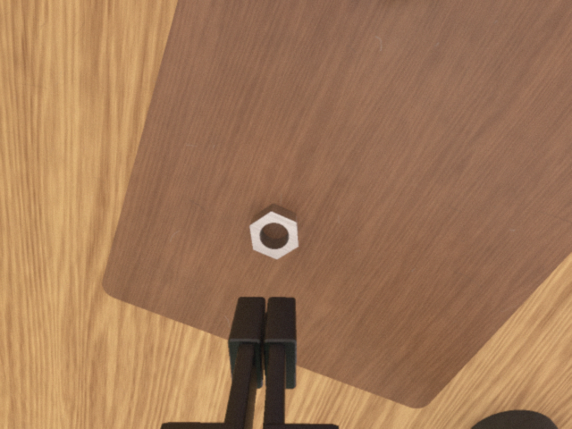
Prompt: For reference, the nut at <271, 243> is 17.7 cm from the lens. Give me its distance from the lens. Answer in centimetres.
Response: 17.7

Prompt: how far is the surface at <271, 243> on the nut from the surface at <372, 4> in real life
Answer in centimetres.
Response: 12.6

